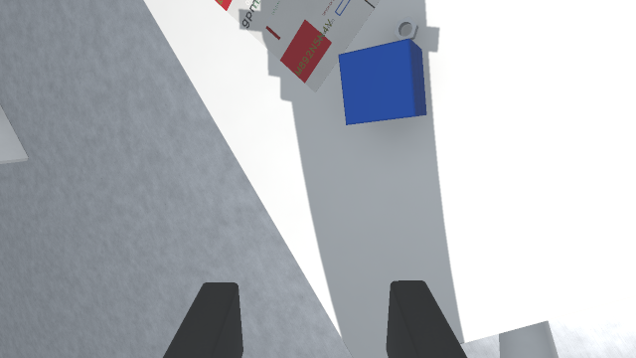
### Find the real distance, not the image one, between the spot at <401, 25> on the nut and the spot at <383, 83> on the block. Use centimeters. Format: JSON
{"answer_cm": 5.5}

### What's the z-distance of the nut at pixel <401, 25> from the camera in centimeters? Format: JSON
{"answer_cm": 22}

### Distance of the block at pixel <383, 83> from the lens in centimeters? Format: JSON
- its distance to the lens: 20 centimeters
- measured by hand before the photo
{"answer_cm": 20}

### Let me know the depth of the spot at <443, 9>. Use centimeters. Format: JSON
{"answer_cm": 21.7}

